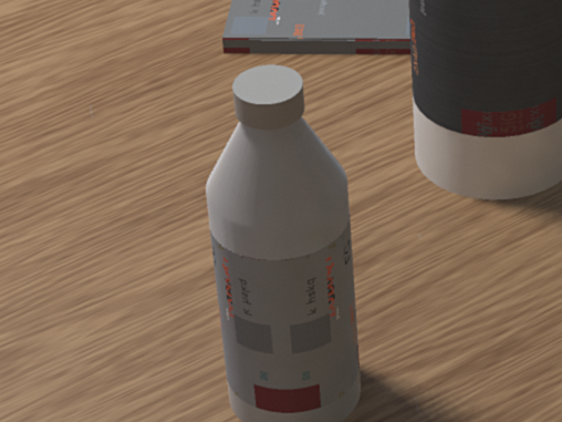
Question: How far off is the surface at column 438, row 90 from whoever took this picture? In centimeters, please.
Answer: 110.6

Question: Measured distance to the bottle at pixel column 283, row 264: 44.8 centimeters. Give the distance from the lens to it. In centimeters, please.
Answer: 44.8

